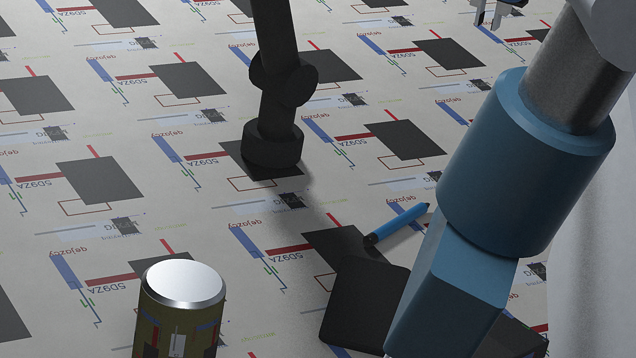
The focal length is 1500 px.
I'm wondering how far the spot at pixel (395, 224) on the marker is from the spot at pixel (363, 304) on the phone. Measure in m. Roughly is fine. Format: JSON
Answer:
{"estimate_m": 0.16}
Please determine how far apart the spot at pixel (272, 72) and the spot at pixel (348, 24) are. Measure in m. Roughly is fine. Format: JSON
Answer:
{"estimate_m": 0.46}
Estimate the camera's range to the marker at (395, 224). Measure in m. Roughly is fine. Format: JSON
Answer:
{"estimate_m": 1.63}
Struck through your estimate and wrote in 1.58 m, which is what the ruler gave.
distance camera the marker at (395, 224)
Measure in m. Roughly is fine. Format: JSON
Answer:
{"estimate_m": 1.58}
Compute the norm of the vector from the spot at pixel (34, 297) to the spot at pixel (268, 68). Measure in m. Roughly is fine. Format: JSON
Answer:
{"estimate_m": 0.39}
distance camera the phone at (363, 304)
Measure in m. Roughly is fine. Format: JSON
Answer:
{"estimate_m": 1.45}
